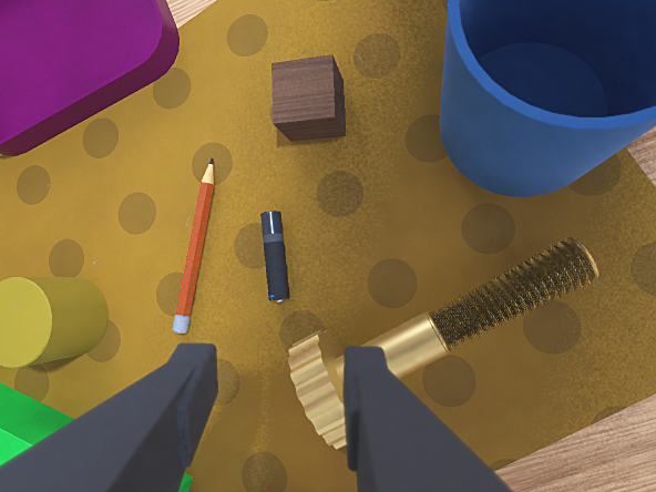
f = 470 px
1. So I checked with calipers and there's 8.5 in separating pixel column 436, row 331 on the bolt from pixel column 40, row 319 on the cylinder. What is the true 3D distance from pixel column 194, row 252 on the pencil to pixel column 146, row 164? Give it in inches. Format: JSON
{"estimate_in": 2.9}
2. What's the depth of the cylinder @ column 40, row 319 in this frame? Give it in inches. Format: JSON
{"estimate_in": 10.3}
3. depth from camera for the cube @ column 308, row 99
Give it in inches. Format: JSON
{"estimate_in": 9.9}
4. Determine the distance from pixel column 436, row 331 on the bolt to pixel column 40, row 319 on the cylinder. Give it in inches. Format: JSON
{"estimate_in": 8.5}
